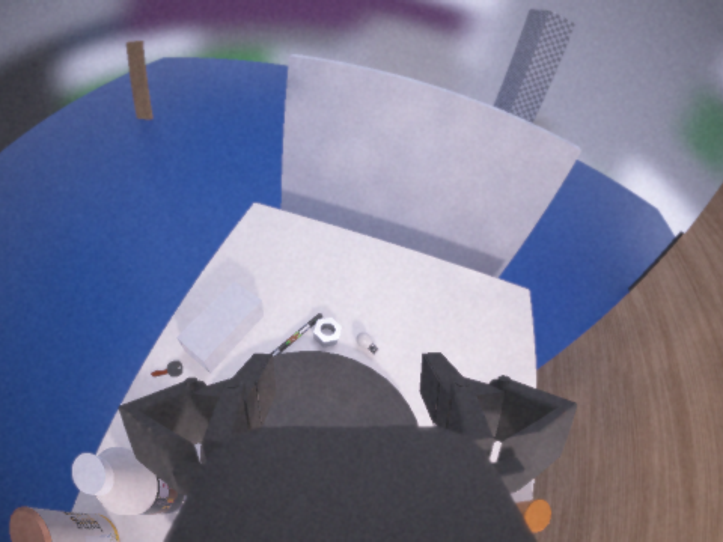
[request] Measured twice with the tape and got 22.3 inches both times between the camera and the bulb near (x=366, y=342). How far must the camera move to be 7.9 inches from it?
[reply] 14.4 inches
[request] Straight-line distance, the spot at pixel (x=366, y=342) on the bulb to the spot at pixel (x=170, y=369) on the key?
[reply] about 13.8 inches
